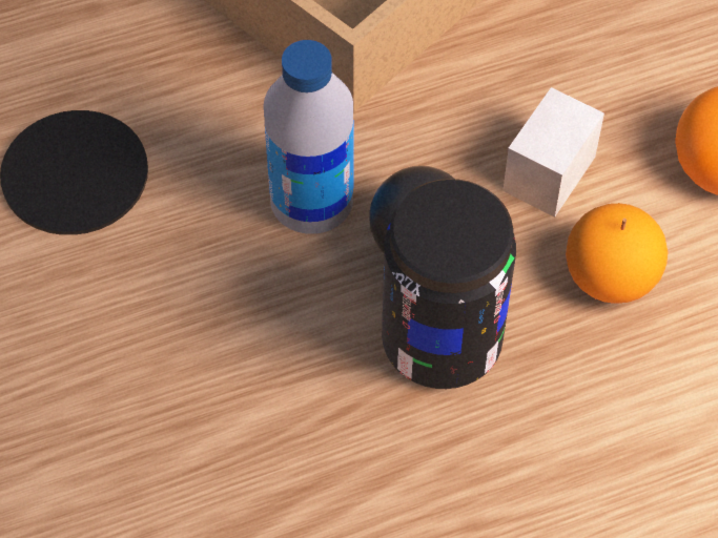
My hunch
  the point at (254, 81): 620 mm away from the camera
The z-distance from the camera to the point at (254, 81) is 1231 mm.
